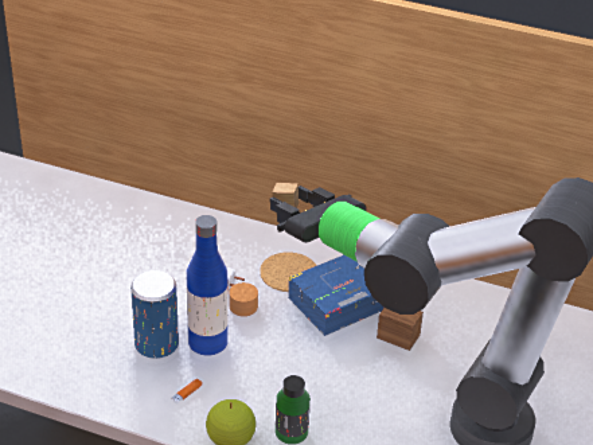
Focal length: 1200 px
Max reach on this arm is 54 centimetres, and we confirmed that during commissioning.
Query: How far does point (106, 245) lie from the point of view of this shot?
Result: 198 centimetres
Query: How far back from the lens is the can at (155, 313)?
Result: 172 centimetres
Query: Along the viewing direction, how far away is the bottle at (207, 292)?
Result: 171 centimetres
